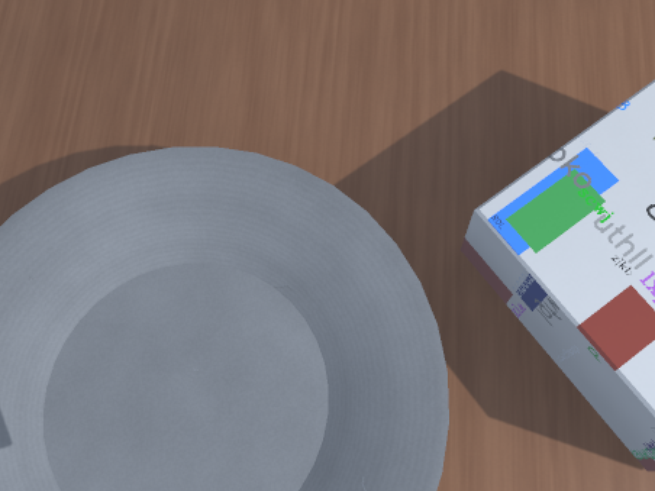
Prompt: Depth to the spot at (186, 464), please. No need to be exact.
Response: 18 cm

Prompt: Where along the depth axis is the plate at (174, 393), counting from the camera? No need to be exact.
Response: 19 cm

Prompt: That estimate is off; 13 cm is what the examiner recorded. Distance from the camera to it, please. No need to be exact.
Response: 13 cm

